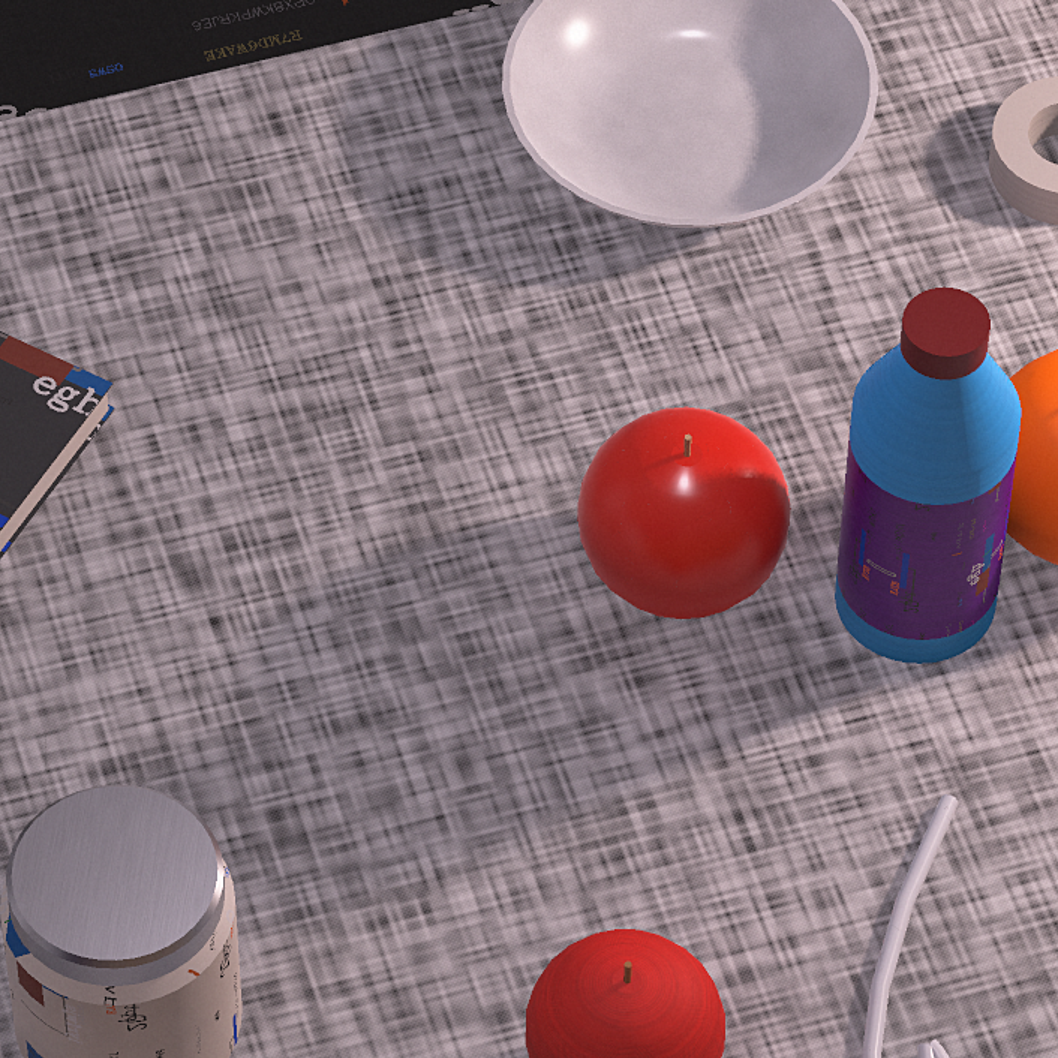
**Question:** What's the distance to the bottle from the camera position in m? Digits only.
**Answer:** 1.94

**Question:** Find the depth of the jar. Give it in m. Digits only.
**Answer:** 1.85

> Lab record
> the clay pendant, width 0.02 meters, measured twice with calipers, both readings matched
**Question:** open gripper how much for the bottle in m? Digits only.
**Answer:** 0.06

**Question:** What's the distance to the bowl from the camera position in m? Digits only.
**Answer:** 2.18

